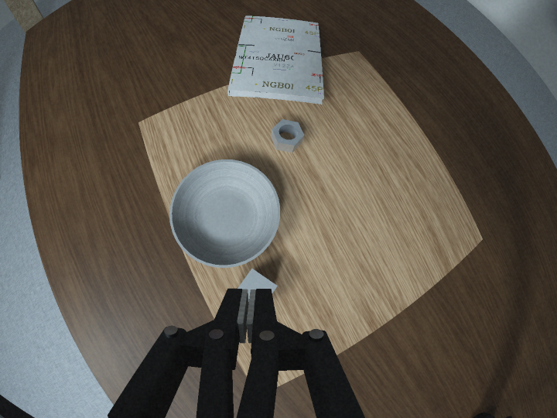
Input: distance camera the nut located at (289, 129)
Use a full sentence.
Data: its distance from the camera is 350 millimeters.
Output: The distance from the camera to the nut located at (289, 129) is 350 millimeters.
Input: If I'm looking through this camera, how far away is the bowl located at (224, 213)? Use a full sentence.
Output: The depth of the bowl located at (224, 213) is 315 millimeters.
